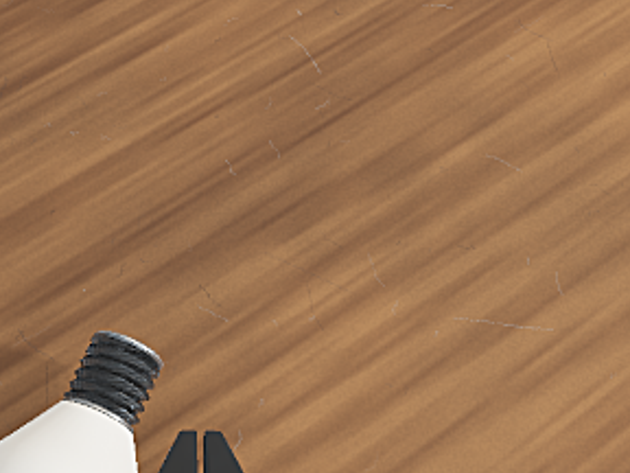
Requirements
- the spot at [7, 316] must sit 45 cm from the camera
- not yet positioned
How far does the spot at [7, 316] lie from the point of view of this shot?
23 cm.

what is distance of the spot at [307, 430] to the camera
It's 22 cm away.

